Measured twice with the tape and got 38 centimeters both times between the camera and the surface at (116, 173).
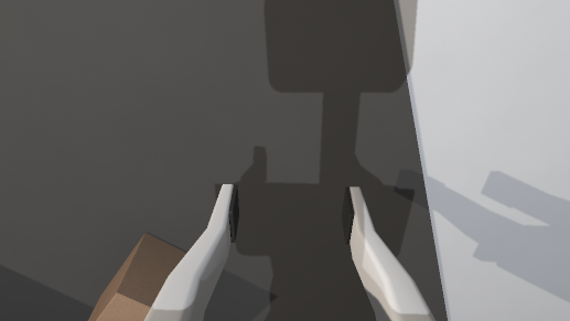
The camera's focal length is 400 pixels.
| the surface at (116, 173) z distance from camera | 38 centimeters |
